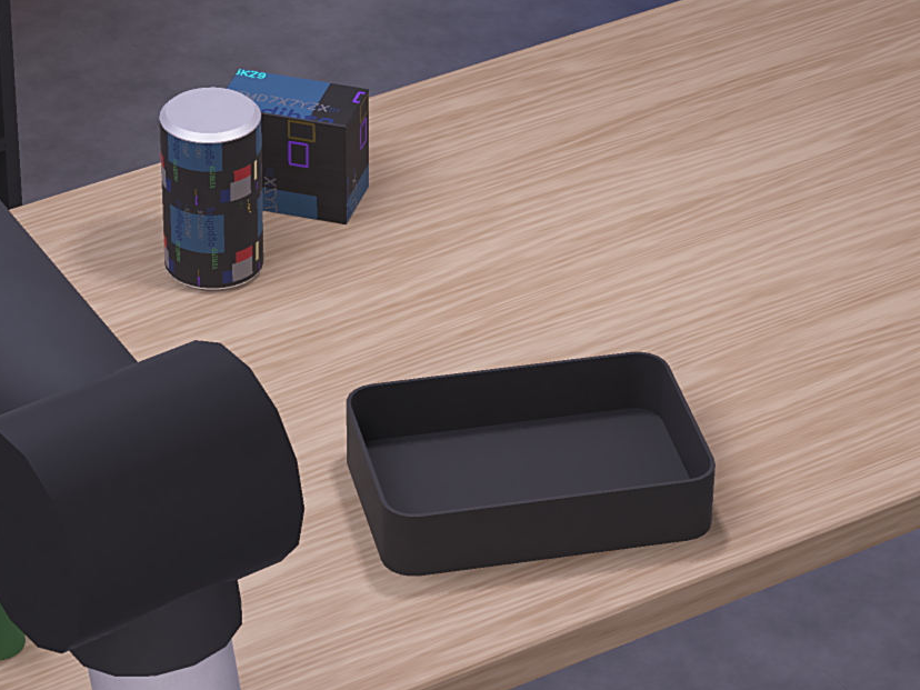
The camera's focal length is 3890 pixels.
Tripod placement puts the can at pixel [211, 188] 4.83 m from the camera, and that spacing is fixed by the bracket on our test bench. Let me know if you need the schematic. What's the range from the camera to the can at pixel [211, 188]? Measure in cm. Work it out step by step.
Distance ≈ 483.0 cm (from the question)
No estimate is needed, so the answer is 483.0 cm.
